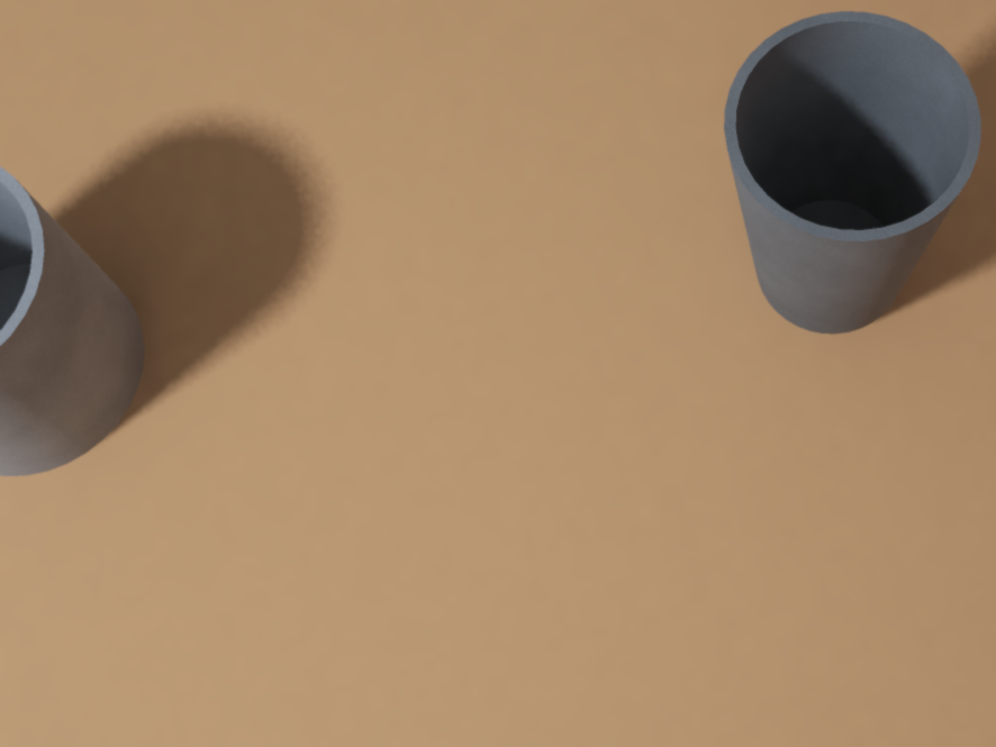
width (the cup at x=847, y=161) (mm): 63
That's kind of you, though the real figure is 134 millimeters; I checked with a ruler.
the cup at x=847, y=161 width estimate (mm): 134
